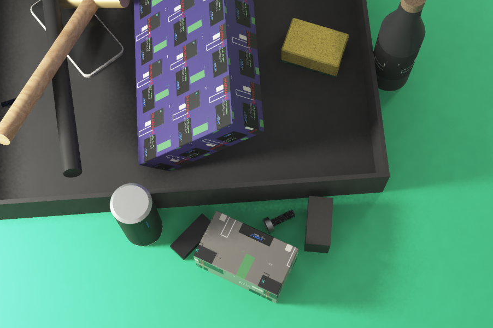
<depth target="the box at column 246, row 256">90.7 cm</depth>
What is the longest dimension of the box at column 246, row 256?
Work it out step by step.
Distance from the camera = 90.7 cm (as stated)
Opposite edges: (202, 236), (288, 276)
Span in pixels = sqrt((288 - 202)^2 + (276 - 236)^2) = 95 px
Focal length ≈ 860 px
True span = distance from the camera * span in pixels / focal length = 90.7 * 95 / 860 = 10.0 cm
